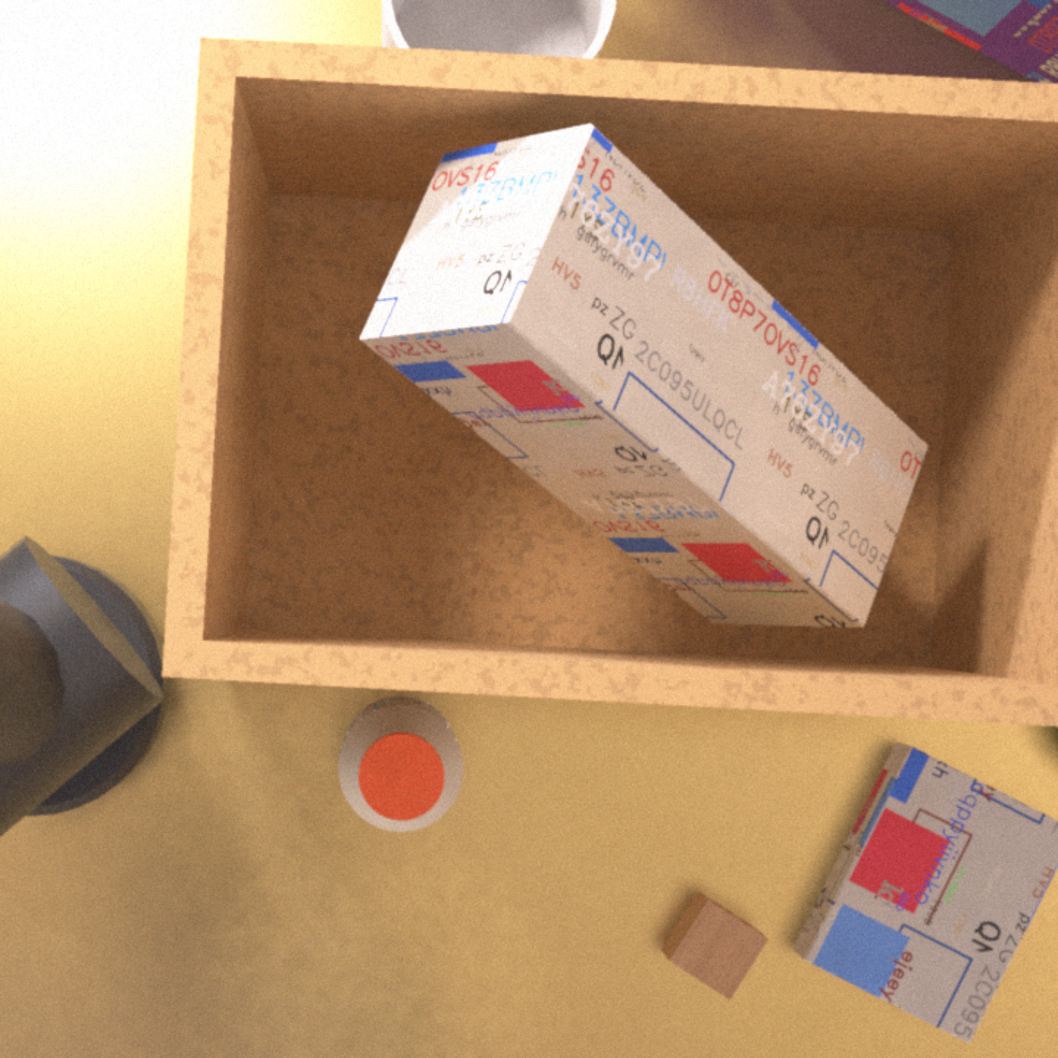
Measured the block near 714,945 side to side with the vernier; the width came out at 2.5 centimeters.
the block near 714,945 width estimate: 2.5 centimeters
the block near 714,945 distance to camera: 71.2 centimeters
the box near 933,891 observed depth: 71.2 centimeters
